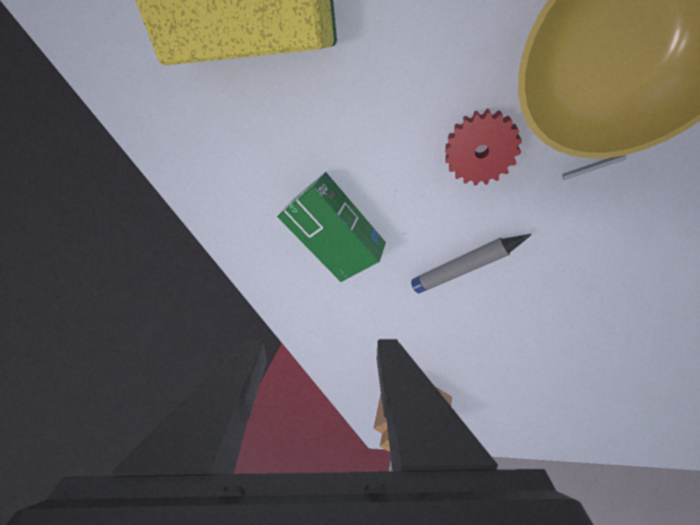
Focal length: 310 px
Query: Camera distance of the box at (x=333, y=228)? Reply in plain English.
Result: Somewhere near 230 millimetres.
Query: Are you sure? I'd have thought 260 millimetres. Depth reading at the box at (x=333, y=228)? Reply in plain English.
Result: 230 millimetres or so.
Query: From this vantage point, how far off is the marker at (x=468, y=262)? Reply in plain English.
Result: The depth is 236 millimetres.
